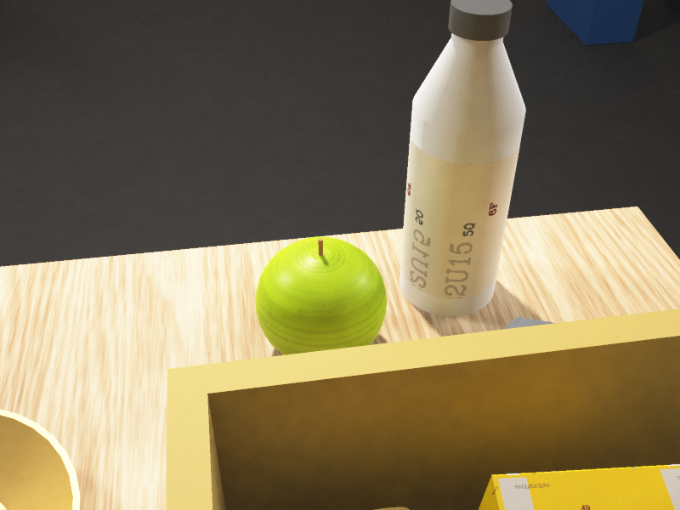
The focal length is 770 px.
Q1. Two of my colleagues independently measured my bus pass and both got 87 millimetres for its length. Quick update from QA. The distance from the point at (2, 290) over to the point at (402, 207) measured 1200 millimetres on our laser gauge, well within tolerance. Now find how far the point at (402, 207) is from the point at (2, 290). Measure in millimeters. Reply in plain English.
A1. Straight line: 1200 millimetres.

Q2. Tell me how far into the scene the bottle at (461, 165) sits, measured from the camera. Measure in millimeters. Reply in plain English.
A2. It's 408 millimetres away.

